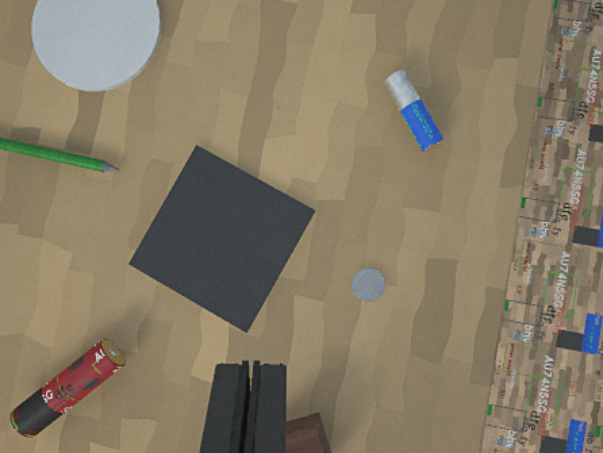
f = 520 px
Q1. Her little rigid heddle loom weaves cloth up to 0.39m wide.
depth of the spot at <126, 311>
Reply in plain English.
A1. The spot at <126, 311> has a depth from the camera of 0.326m.

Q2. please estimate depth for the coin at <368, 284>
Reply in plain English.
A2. The z-distance from the camera to the coin at <368, 284> is 0.315m.

